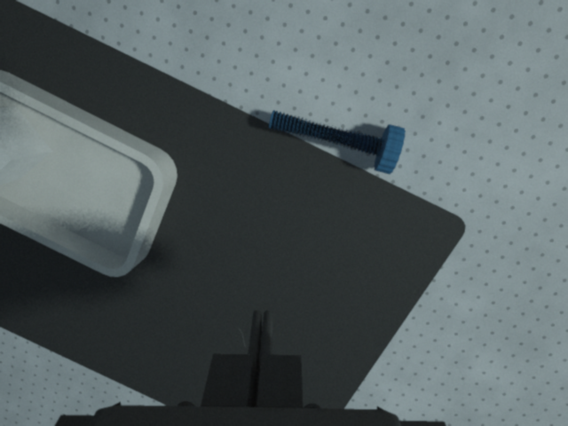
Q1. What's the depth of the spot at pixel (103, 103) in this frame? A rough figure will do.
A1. 0.27 m.

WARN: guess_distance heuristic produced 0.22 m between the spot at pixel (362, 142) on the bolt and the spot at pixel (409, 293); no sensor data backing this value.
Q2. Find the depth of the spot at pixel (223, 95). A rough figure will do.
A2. 0.25 m.

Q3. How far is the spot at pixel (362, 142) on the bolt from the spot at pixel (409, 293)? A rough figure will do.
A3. 0.12 m.

